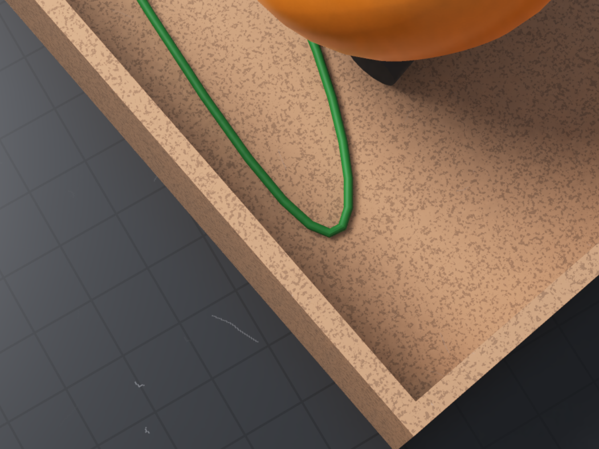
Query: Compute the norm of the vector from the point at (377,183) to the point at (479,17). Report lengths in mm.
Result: The straight-line distance between the point at (377,183) and the point at (479,17) is 119 mm.
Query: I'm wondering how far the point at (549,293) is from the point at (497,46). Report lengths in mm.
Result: The vector from the point at (497,46) to the point at (549,293) has a length of 137 mm.
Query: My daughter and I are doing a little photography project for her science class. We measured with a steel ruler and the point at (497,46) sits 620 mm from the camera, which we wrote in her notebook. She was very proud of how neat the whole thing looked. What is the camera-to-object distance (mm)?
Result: The camera sees the point at (497,46) at a depth of 620 mm.
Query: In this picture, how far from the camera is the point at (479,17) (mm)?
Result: The camera is separated from the point at (479,17) by 503 mm.
